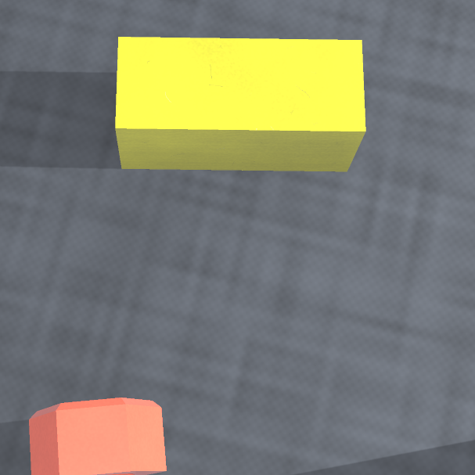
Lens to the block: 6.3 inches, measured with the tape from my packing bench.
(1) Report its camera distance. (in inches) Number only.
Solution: 6.3
